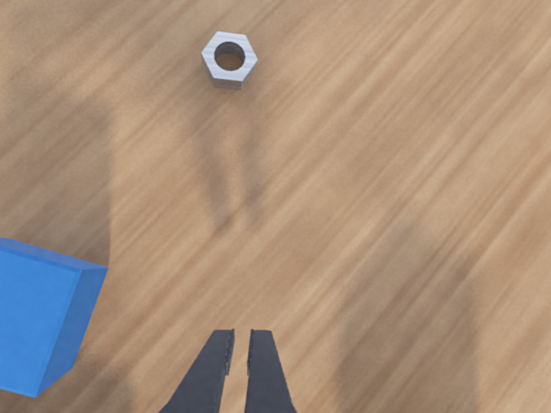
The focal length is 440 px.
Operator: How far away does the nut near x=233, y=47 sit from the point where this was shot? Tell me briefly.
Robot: Around 0.149 m.
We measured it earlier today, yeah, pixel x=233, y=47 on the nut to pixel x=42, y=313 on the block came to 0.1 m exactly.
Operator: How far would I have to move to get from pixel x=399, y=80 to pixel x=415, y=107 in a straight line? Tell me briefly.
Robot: 0.011 m
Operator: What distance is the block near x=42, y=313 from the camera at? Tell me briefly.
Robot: The depth is 0.105 m.
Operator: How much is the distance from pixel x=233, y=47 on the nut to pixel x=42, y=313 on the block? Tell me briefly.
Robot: It comes to 0.1 m.
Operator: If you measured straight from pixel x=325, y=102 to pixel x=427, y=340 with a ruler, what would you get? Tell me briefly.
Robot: Straight line: 0.09 m.
